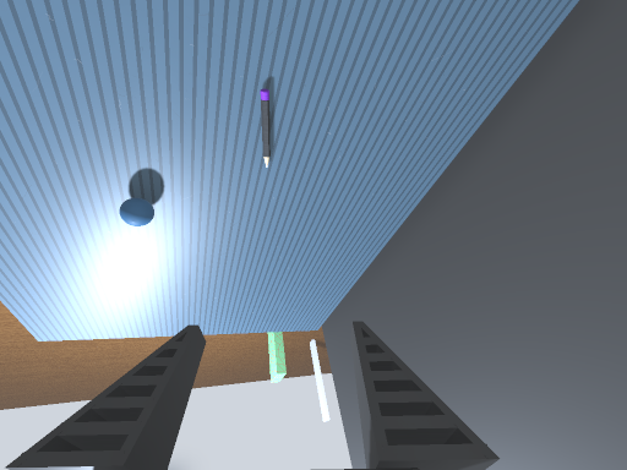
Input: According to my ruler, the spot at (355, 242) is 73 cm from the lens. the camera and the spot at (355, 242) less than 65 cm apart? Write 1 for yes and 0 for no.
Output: 0
